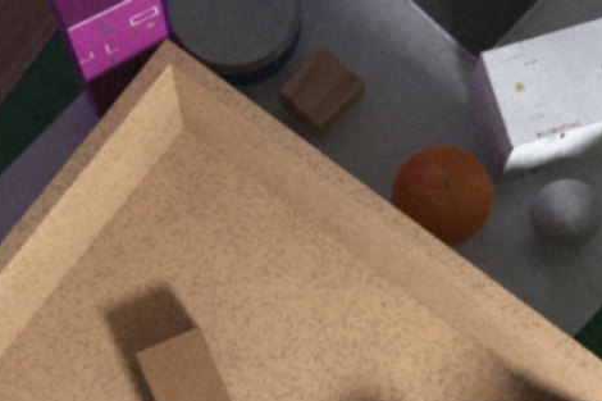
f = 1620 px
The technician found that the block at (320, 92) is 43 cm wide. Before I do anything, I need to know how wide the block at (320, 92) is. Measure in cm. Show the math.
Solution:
43 cm can't be right, so I'll go by the picture.
Depth ≈ 97.7 cm
Endpoints: (296, 118), (346, 66)
Size in the image = √((346 - 296)² + (118 - 66)²) = 72 px
Actual size = depth · size in the image / focal length = 97.7 · 72 / 1620 = 4.3 cm
